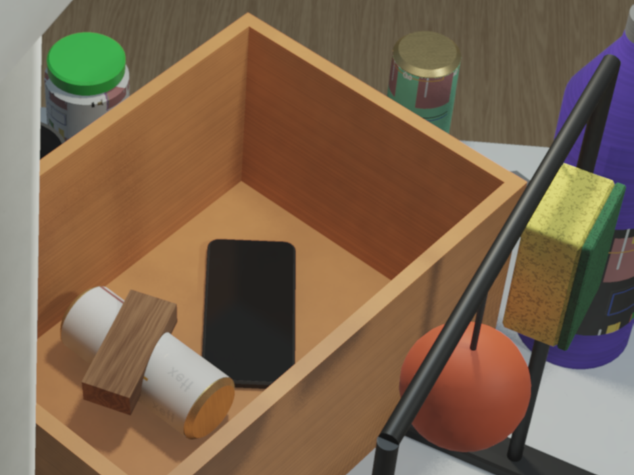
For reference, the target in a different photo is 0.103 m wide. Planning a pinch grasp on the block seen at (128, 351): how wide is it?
Approximately 0.037 m.

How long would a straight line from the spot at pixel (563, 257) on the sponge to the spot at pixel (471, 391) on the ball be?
approx 0.088 m

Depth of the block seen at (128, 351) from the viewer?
Looks like 1.328 m.

